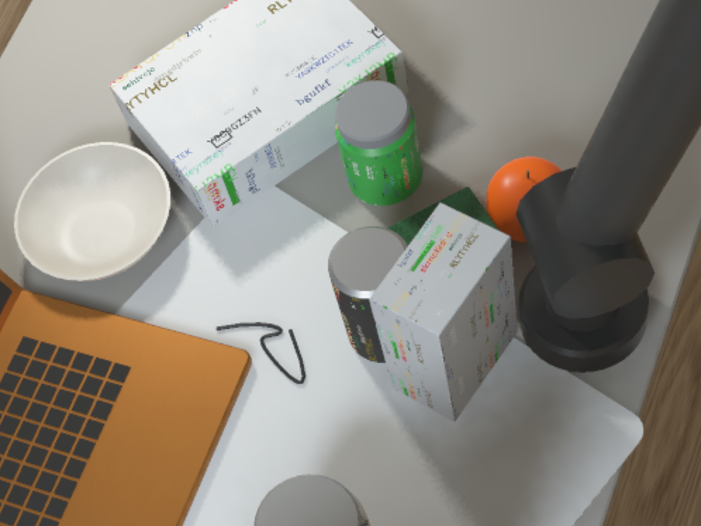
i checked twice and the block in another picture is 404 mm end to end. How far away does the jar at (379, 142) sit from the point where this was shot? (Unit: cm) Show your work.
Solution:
Physical size ≈ 11.3 cm
Opposite edges: (364, 83), (394, 203)
Size in the image = sqrt((394 - 364)^2 + (203 - 83)^2) = 124 px
Focal length ≈ 1390 px
Depth = focal length * physical size / size in the image = 1390 * 11.3 / 124 = 126.7 cm
